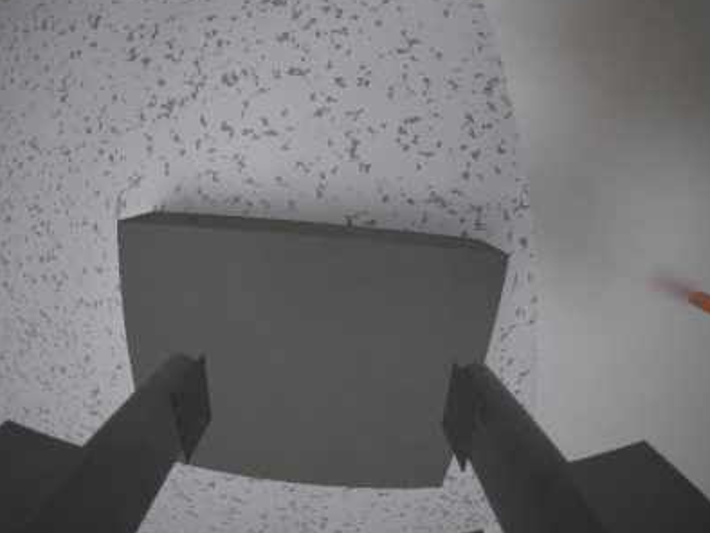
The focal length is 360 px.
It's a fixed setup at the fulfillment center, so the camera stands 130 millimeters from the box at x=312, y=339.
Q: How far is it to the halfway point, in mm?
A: It works out to 65 millimeters.
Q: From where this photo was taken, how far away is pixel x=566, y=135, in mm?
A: That's 795 millimeters.
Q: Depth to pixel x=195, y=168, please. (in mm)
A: It's 143 millimeters away.
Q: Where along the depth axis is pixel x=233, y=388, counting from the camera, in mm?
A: 135 millimeters from the camera.
